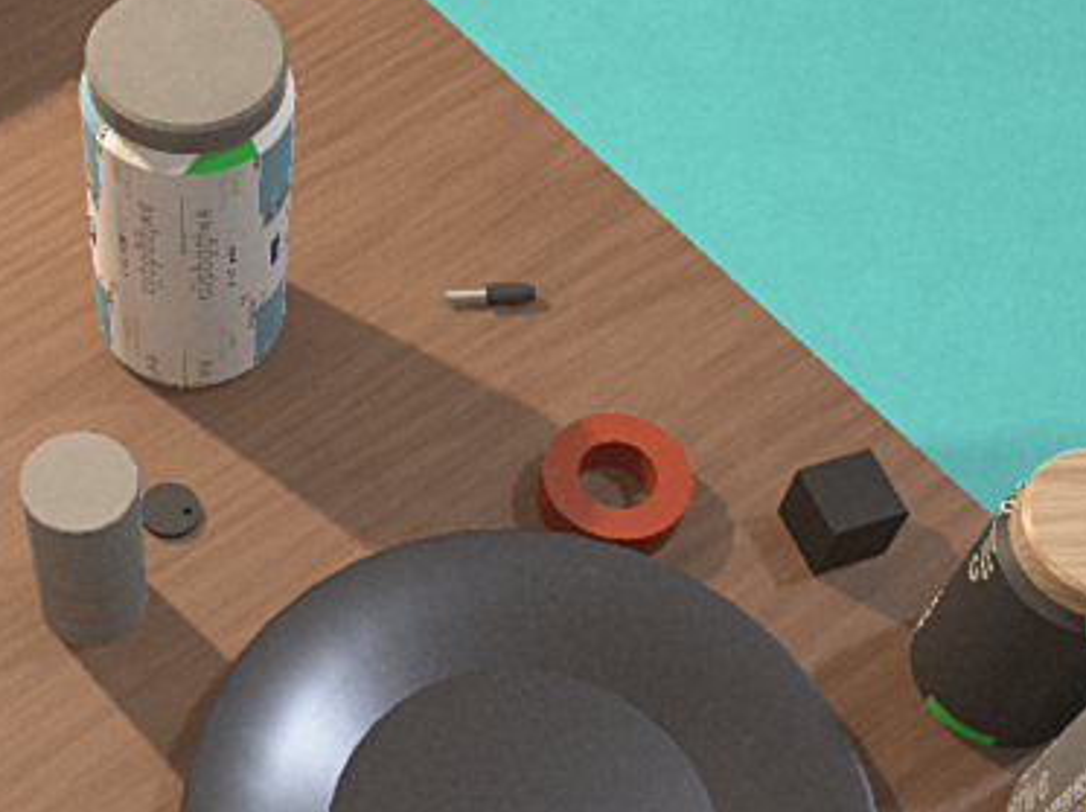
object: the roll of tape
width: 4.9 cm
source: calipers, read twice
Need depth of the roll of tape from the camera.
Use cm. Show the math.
Physical span = 4.9 cm (your figure)
Opposite edges: (545, 462), (689, 497)
Span in pixels = sqrt((689 - 545)^2 + (497 - 462)^2) = 148 px
Focal length ≈ 1900 px
Depth = focal length * physical span / span in pixels = 1900 * 4.9 / 148 = 62.9 cm
